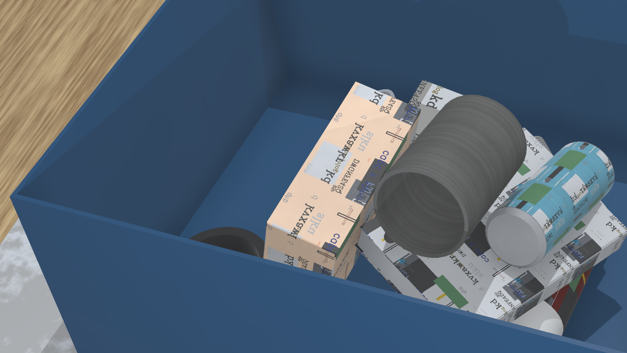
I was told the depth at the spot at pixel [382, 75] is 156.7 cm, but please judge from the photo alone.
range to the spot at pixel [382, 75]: 152.3 cm
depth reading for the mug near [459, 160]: 113.6 cm
